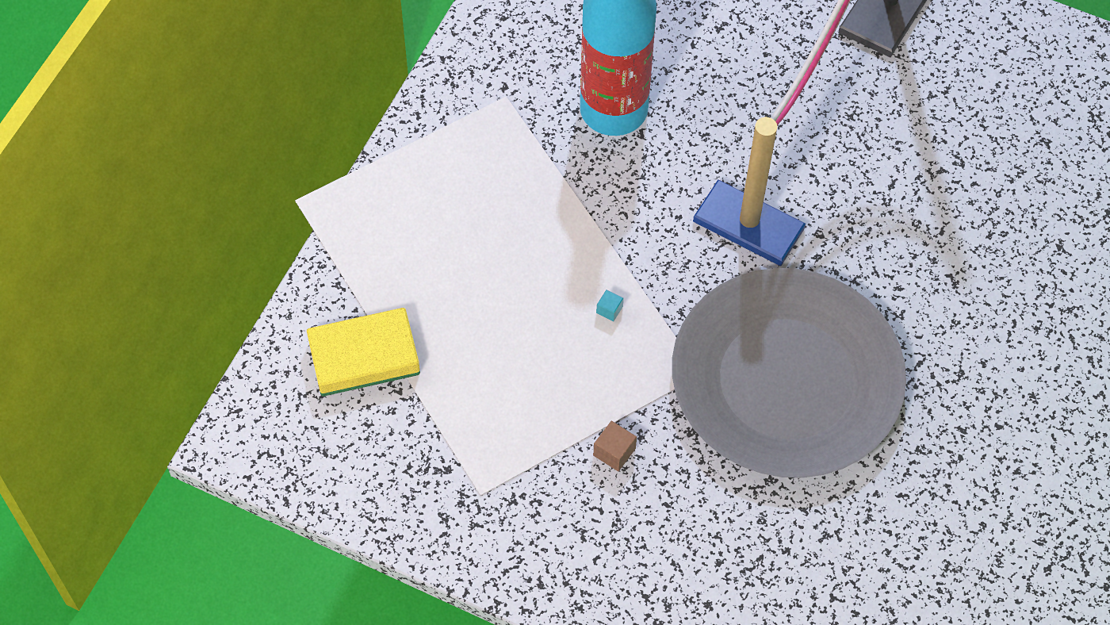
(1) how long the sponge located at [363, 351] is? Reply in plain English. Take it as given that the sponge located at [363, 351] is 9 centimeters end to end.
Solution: The longest visible dimension of the sponge located at [363, 351] is 9 centimeters.
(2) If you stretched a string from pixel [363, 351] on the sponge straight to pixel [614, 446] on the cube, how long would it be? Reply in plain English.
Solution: In the real scene, pixel [363, 351] on the sponge and pixel [614, 446] on the cube are separated by 24 centimeters, point to point.
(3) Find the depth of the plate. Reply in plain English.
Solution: Seen from the camera, the plate lies at a depth of 182 centimeters.
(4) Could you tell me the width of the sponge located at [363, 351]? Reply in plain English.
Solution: Width-wise, the sponge located at [363, 351] comes in at 6 centimeters.
